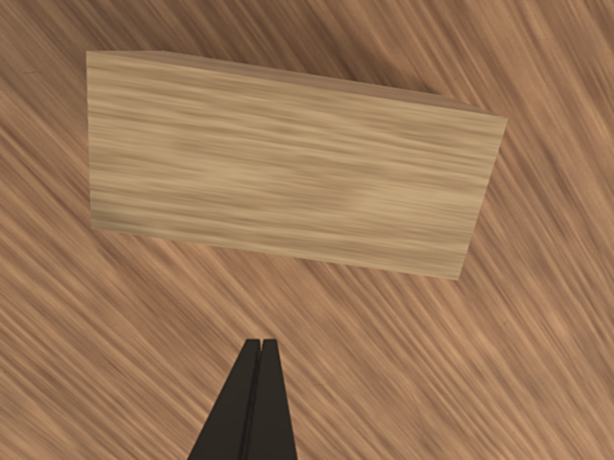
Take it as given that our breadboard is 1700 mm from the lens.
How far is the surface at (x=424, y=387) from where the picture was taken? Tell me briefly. About 267 mm.
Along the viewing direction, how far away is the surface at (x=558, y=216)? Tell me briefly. It's roughly 227 mm from the lens.
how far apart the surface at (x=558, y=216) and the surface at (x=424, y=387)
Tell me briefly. Roughly 122 mm.
